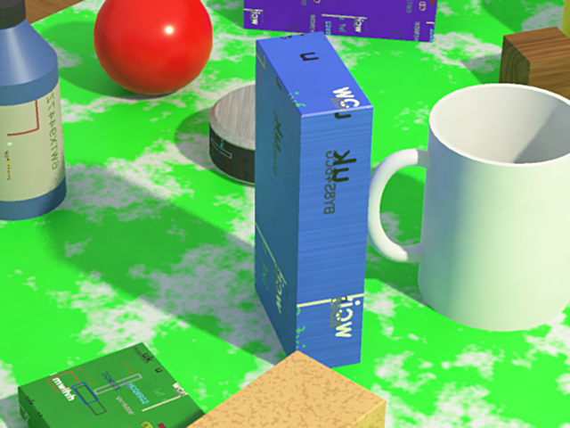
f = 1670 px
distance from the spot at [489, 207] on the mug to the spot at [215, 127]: 235 millimeters.
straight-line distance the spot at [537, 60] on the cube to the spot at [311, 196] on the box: 339 millimeters.
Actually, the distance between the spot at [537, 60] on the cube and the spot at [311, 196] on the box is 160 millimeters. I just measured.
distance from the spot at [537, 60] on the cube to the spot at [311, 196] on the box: 160 millimeters.
